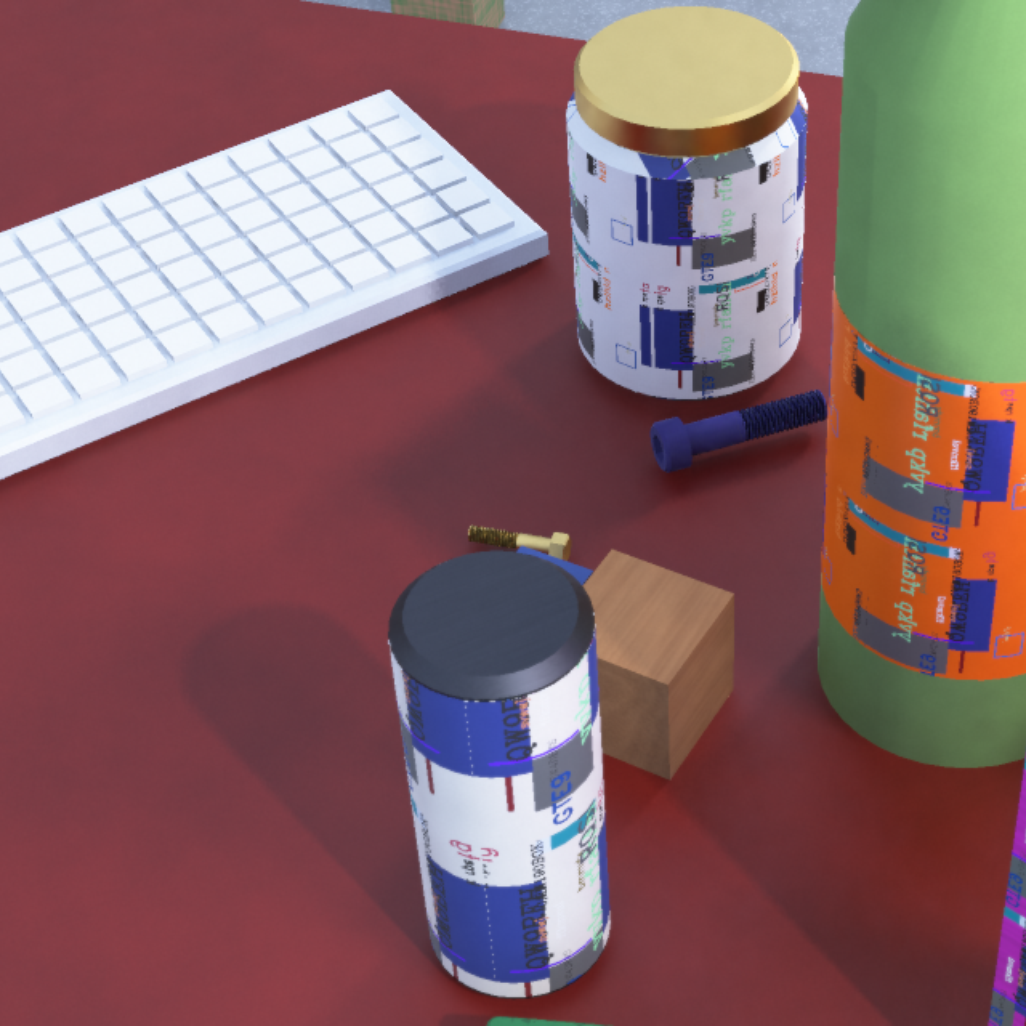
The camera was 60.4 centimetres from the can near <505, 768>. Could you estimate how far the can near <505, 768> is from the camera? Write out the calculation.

Distance: about 60.4 cm (as stated)
No estimate is needed, so the answer is 60.4 cm.
